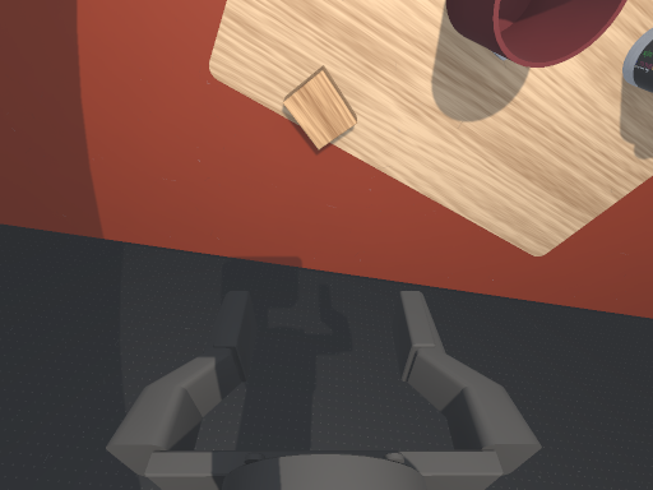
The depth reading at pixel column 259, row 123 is 0.357 m.
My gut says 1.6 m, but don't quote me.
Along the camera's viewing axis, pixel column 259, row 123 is 0.357 m out.
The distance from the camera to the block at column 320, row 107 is 0.32 m.
